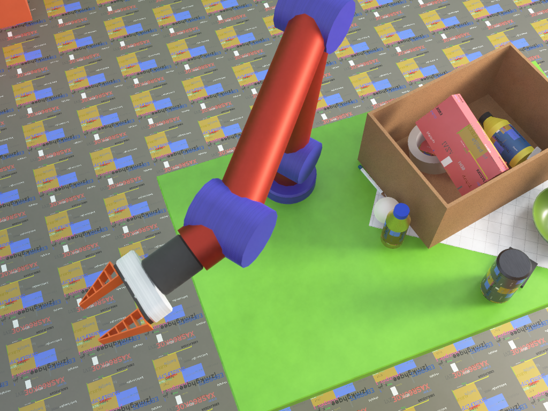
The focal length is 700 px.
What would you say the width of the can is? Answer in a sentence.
The width of the can is 6 centimetres.
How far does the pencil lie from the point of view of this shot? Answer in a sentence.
The depth of the pencil is 152 centimetres.
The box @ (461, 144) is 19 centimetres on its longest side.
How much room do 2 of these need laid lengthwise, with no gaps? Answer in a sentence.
It works out to 38 centimetres.
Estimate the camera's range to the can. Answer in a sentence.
The z-distance from the camera to the can is 136 centimetres.
